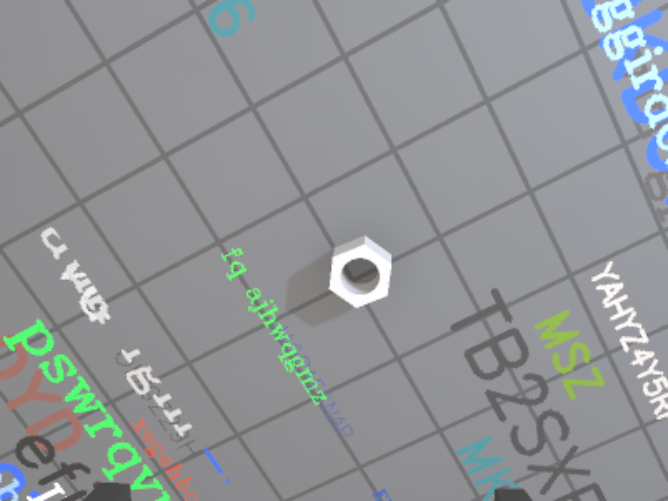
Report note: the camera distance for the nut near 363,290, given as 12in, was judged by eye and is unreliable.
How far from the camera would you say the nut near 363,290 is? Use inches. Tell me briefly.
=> Along the camera's viewing axis, the nut near 363,290 is 12.3in out.
